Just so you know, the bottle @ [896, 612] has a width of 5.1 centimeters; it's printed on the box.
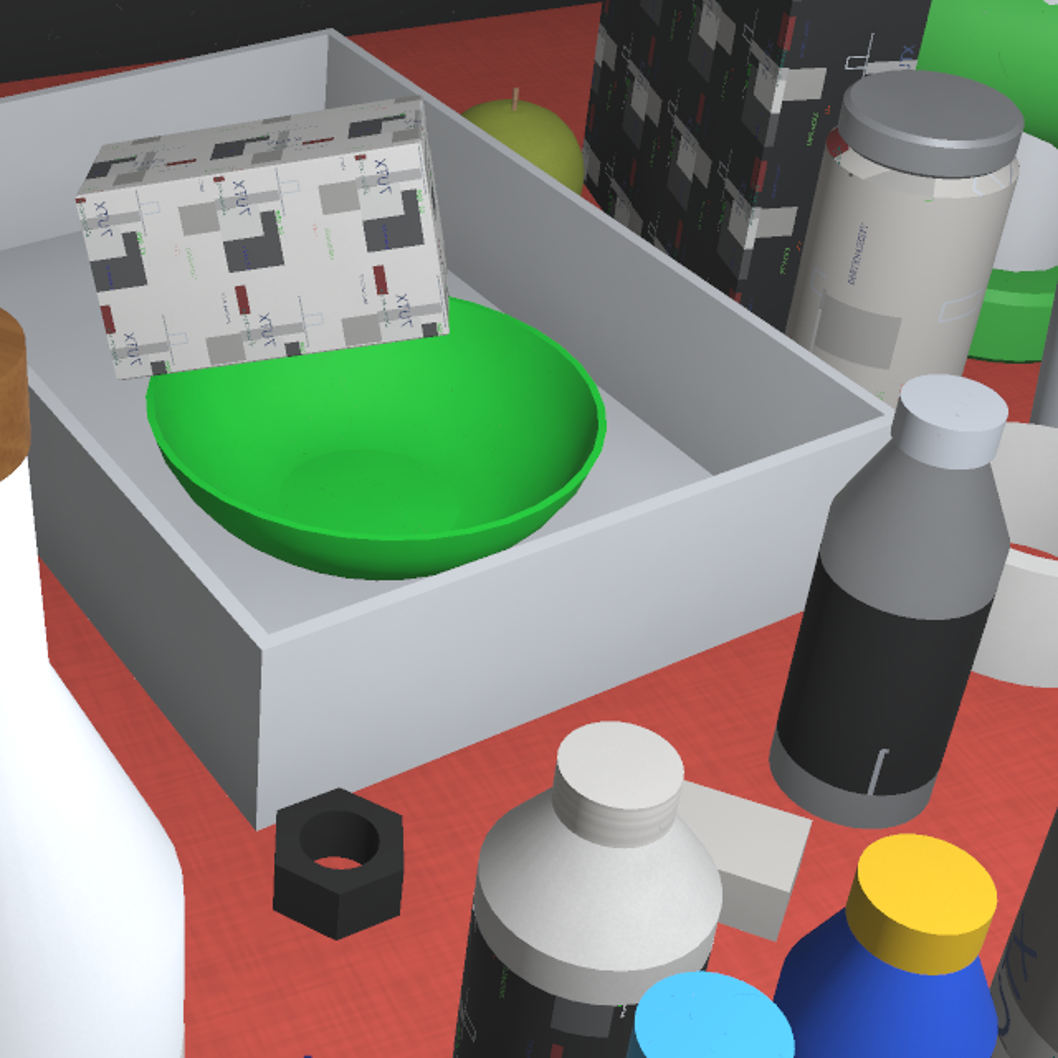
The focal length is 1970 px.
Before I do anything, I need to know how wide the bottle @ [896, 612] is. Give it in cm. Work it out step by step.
Physical span = 5.1 cm (from the question)
There's nothing to calculate: the width is 5.1 cm.
